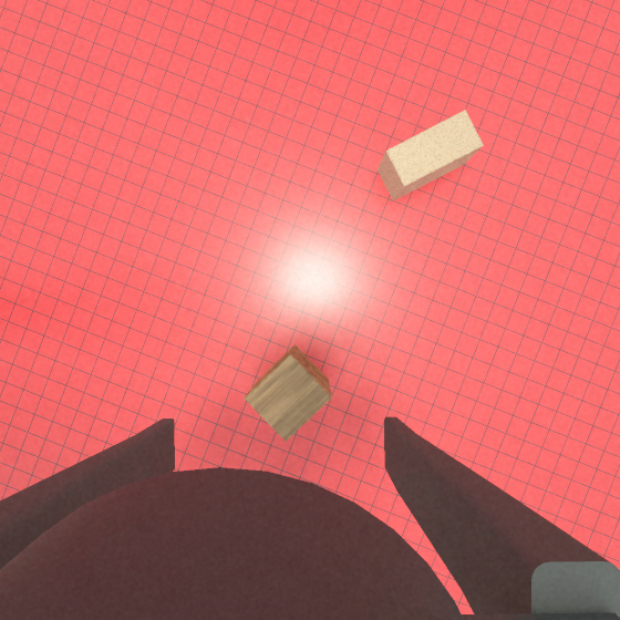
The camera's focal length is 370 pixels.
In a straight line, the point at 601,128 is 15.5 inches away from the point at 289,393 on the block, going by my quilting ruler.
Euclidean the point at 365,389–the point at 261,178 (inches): 9.1
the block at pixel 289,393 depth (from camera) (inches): 11.5
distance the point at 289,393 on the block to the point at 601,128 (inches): 15.5
